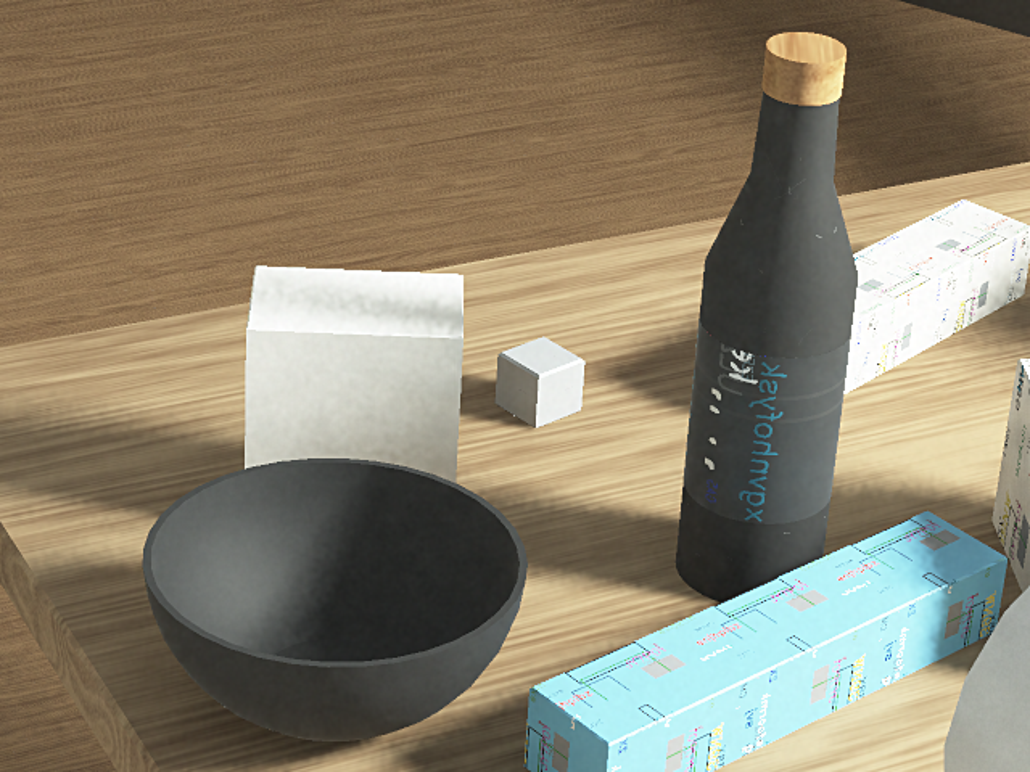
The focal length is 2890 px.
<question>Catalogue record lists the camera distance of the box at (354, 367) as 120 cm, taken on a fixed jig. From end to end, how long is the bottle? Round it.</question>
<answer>24 cm.</answer>
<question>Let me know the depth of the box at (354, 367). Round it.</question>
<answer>120 cm.</answer>
